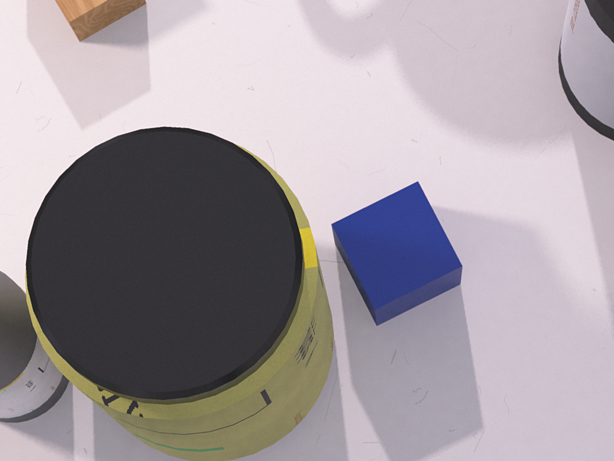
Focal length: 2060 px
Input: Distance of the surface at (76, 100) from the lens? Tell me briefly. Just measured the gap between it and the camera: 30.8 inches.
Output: 30.8 inches, going by the figure you gave.
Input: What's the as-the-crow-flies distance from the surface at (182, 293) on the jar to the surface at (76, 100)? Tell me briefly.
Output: 7.6 inches
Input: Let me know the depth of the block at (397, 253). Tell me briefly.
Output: Depth: 28.7 inches.
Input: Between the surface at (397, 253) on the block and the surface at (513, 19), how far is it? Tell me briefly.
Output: I get 4.4 inches.
